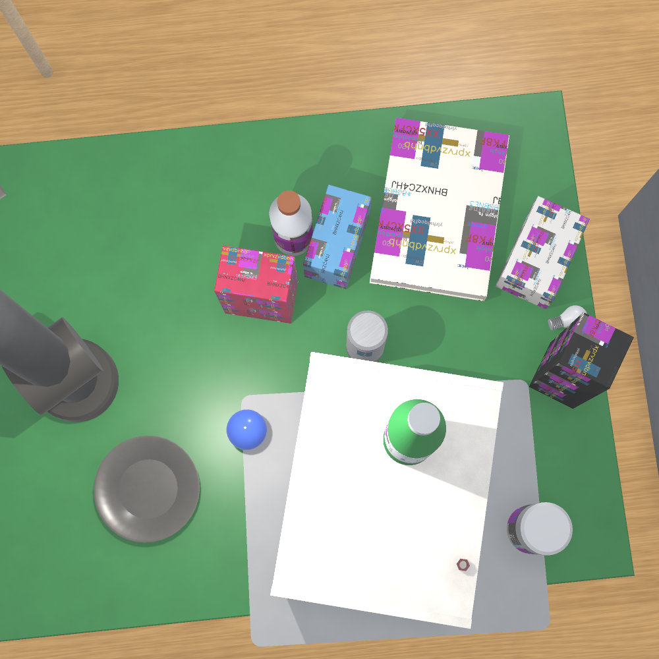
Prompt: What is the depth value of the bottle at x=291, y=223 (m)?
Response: The depth is 1.45 meters.

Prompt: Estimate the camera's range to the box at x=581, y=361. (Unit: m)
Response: It's 1.33 meters away.

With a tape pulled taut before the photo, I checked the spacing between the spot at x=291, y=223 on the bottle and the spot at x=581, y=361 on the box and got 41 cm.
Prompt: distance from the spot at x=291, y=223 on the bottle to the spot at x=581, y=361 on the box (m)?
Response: 0.41 meters, going by the figure you gave.

